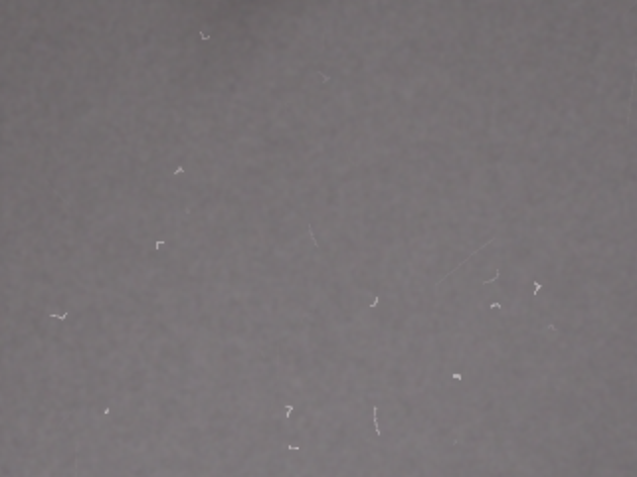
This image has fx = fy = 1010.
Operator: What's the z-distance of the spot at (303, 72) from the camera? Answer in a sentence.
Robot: Along the camera's viewing axis, the spot at (303, 72) is 0.137 m out.
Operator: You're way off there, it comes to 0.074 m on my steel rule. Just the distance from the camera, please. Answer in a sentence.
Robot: Along the camera's viewing axis, the spot at (303, 72) is 0.074 m out.
